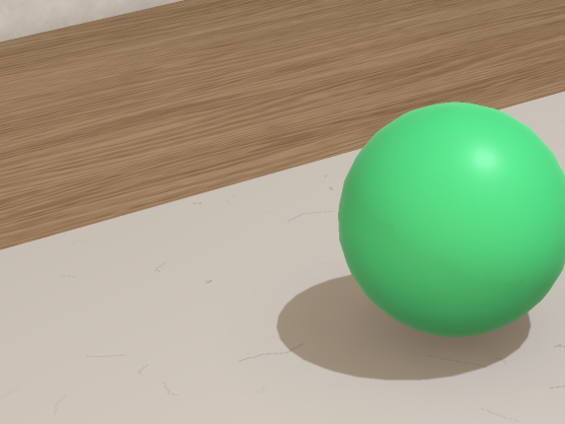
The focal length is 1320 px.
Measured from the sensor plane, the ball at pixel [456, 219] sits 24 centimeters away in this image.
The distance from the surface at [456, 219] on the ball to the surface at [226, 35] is 253.1 centimeters.
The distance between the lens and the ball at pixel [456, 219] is 24 centimeters.
